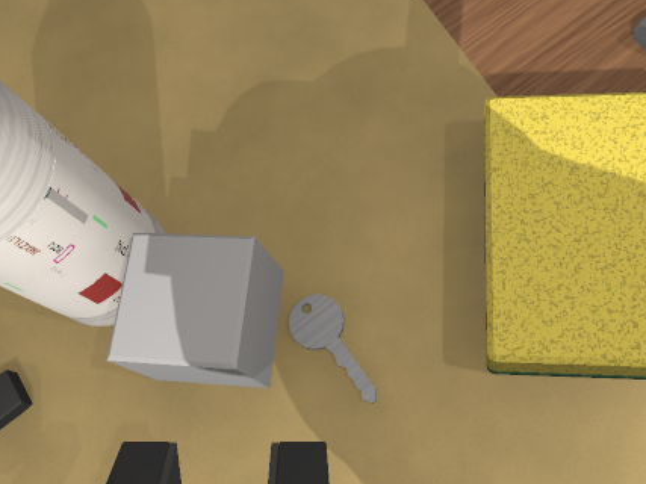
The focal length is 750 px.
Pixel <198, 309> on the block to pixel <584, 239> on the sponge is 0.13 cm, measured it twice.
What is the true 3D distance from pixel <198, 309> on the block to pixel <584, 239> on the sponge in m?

It looks closer to 0.129 m, so I'd double-check that 0.13 cm.

